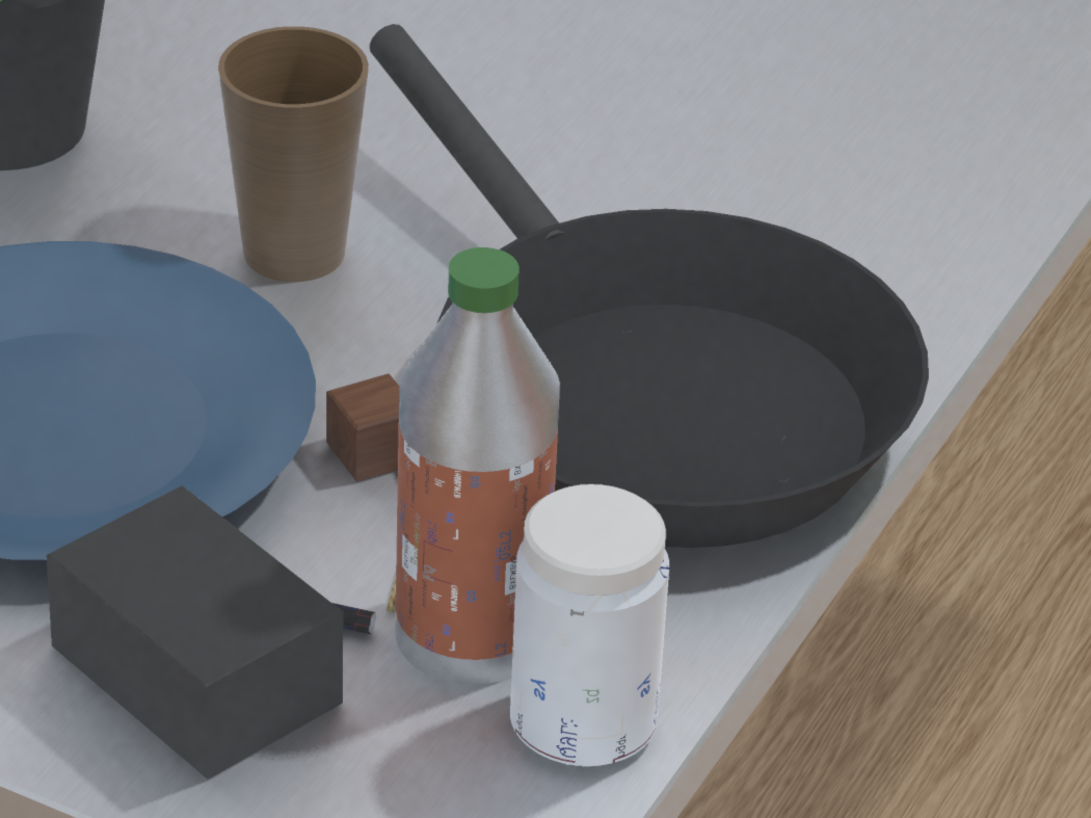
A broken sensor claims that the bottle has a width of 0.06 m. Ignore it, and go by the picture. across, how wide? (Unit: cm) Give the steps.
Depth ≈ 162.1 cm
Opposite edges: (398, 464), (555, 467)
Span in the image = √((555 - 398)² + (467 - 464)²) = 157 px
Focal length ≈ 3710 px
Real span = depth × span in the image / focal length = 162.1 × 157 / 3710 = 6.9 cm
